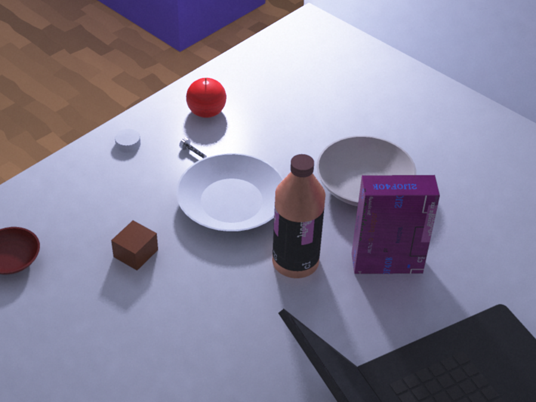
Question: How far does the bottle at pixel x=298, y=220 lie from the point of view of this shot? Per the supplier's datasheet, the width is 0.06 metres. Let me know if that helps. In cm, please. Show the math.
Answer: Physical span ~ 6.0 cm (given)
Edge pixels: (274, 214), (323, 217)
Span in pixels = sqrt((323 - 274)**2 + (217 - 214)**2) = 49 px
Focal length ~ 930 px
Depth = focal length * physical span / span in pixels = 930 * 6.0 / 49 = 113.9 cm
